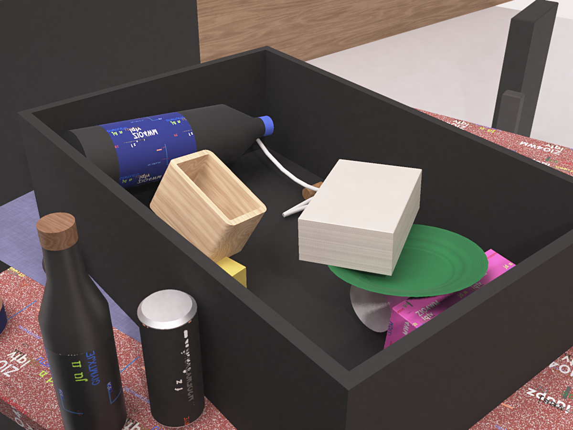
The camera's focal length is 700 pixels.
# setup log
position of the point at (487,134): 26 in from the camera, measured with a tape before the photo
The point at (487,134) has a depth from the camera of 26 in.
